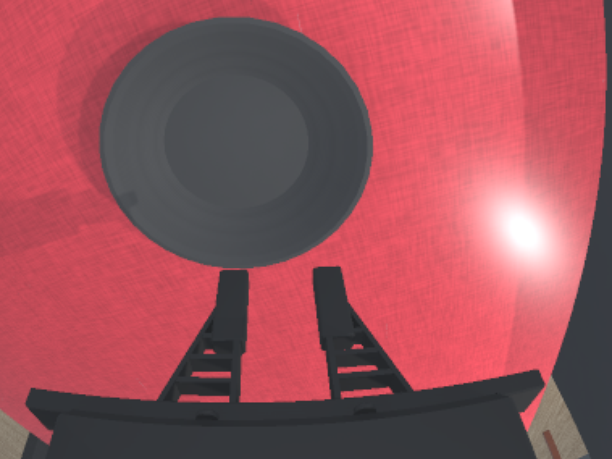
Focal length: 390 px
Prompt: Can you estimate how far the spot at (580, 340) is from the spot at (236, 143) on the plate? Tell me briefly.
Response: 36 in or so.

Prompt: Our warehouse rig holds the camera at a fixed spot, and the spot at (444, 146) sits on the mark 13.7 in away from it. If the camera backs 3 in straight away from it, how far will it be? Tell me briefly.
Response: It works out to 16.7 in.

